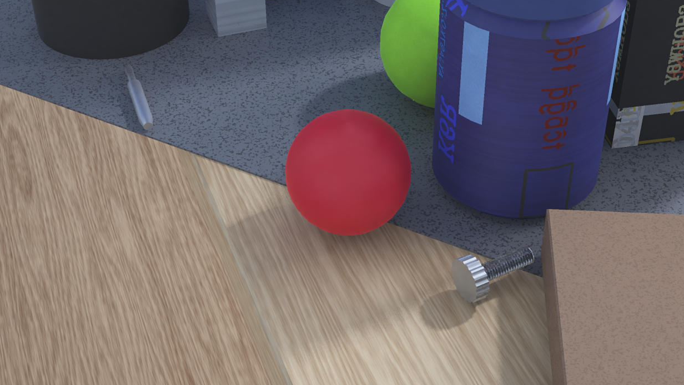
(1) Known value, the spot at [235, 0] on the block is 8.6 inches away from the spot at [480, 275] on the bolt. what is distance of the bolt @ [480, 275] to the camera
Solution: ~15.8 inches
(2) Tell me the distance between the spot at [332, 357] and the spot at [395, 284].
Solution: ~1.7 inches
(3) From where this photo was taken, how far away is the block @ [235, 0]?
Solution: ~21.6 inches
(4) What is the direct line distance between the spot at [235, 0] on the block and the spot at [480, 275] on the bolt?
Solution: 8.6 inches
